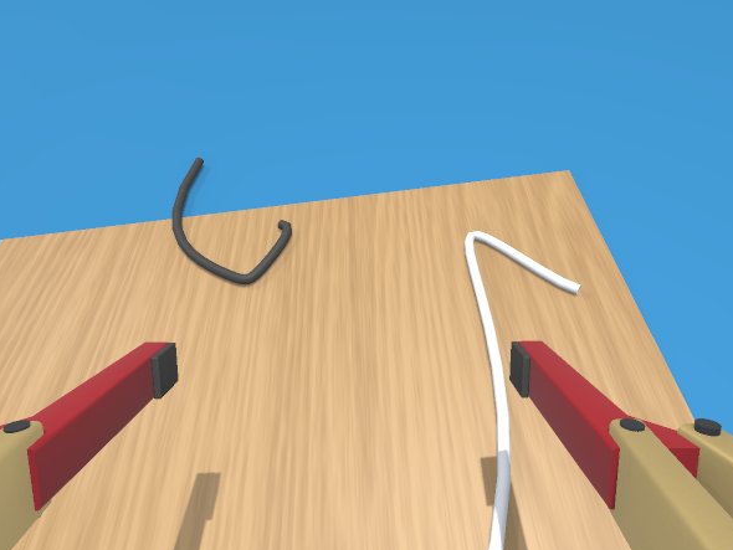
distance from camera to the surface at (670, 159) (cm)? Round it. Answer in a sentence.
The surface at (670, 159) has a depth from the camera of 32 cm.
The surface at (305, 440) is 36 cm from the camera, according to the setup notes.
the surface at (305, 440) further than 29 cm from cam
yes
